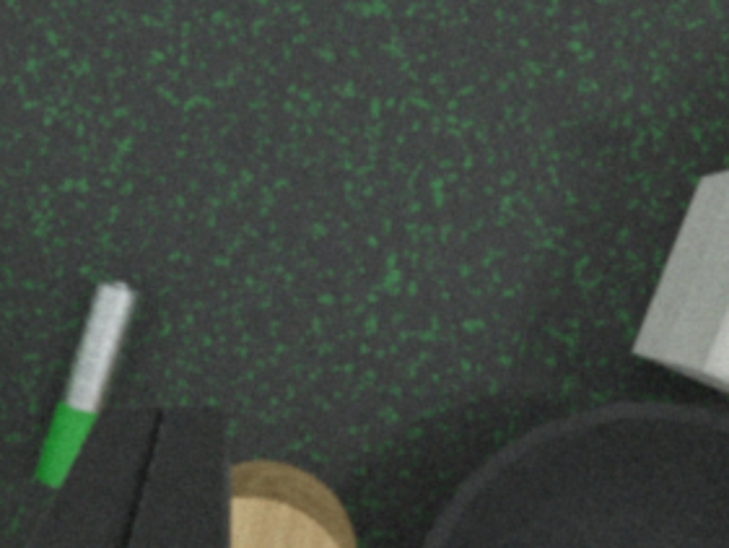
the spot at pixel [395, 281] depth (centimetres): 20
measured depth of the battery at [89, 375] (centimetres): 19
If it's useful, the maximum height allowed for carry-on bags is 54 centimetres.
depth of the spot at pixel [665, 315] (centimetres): 19
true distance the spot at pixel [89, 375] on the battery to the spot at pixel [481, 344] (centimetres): 9
